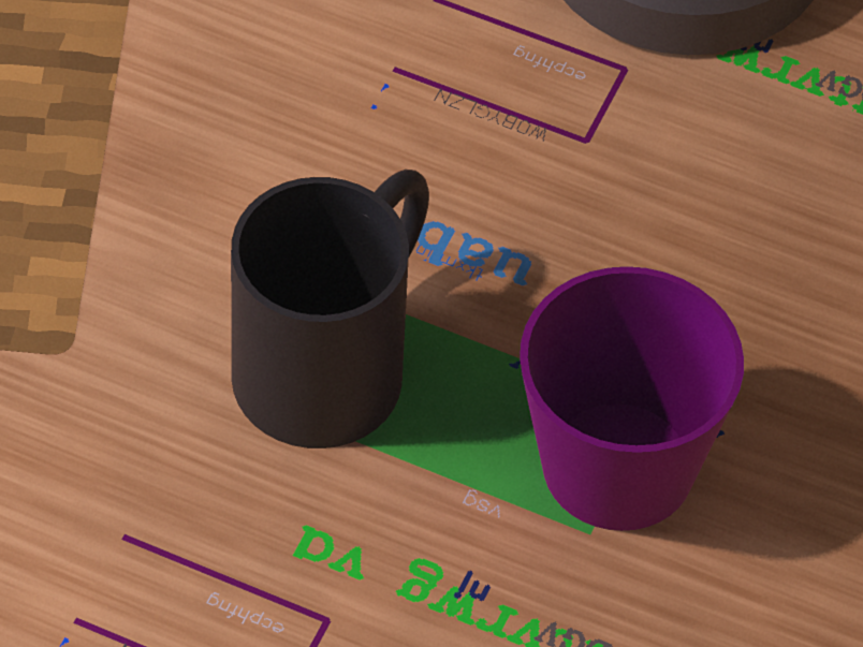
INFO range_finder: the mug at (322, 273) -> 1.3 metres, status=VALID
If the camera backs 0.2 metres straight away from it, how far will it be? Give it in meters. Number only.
1.5

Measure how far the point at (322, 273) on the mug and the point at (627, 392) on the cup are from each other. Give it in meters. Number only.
0.09

